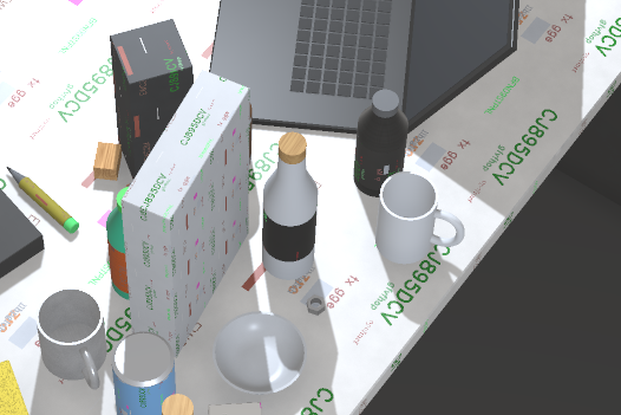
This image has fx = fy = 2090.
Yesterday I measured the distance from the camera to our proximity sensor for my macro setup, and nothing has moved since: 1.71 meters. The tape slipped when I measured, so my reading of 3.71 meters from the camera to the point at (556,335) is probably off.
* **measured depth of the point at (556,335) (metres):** 3.28
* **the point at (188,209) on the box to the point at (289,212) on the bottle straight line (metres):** 0.17
